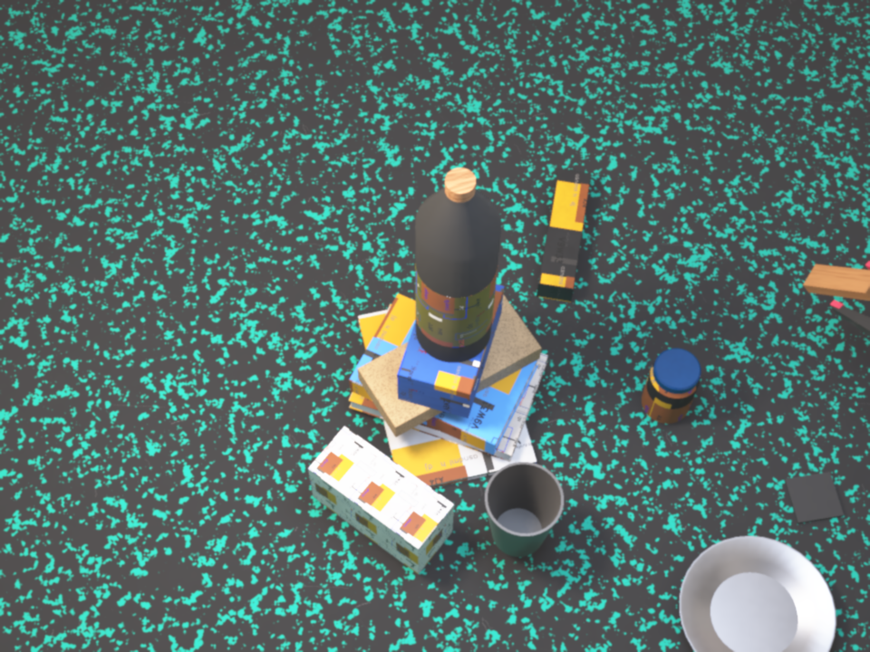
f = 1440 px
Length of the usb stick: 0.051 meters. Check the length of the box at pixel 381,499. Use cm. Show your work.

Depth: about 167.7 cm
Opposite edges: (320, 454), (442, 543)
Apparent span = sqrt((442 - 320)^2 + (543 - 454)^2) = 151 px
True span = depth * apparent span / focal length = 167.7 * 151 / 1440 = 17.6 cm
